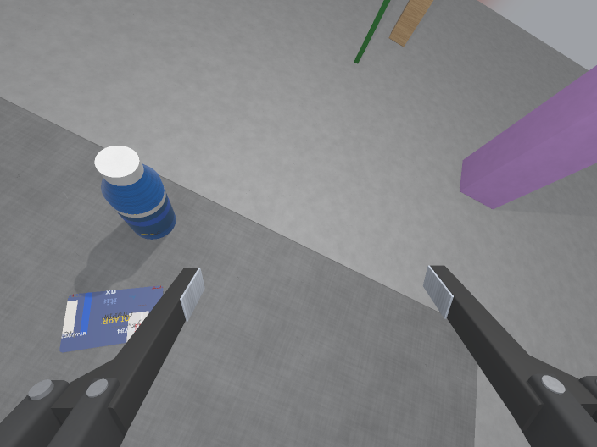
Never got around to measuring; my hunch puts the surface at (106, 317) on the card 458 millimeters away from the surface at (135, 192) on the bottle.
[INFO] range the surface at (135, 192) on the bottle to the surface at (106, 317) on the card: 141 millimeters.
